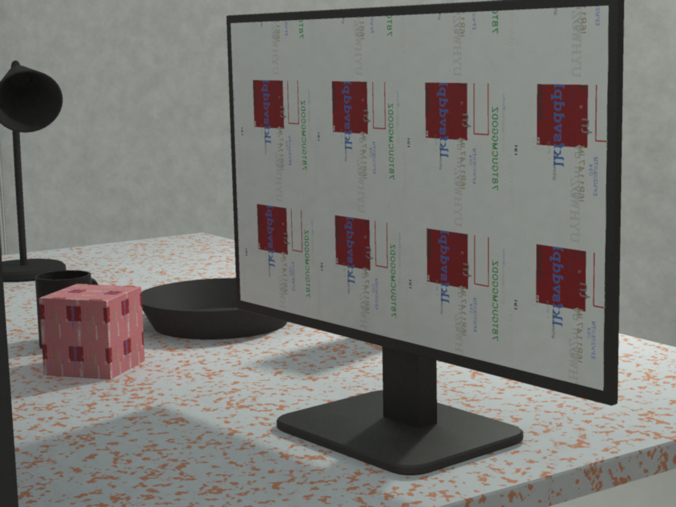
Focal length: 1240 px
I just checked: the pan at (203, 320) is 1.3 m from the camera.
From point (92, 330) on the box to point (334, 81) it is 0.36 m.
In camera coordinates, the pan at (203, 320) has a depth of 1.3 m.
